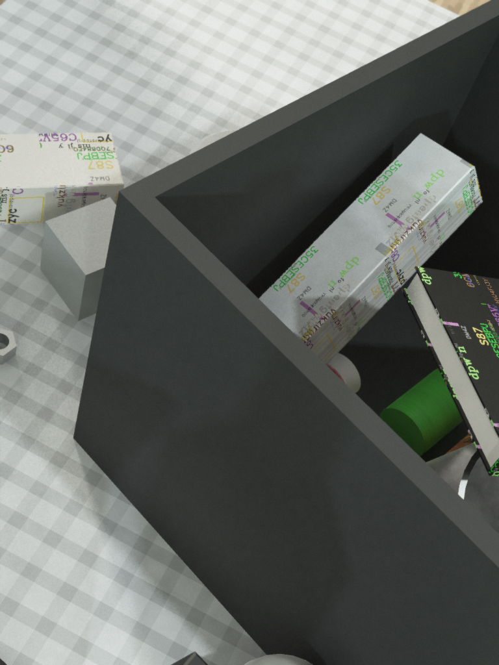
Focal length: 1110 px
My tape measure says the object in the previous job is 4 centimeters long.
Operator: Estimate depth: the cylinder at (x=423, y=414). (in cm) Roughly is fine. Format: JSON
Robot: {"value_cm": 69}
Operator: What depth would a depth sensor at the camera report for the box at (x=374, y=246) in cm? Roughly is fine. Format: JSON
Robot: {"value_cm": 62}
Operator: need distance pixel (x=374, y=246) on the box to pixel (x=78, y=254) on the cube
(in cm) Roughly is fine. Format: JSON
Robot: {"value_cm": 19}
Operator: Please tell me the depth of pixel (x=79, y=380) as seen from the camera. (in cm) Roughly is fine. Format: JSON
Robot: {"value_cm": 69}
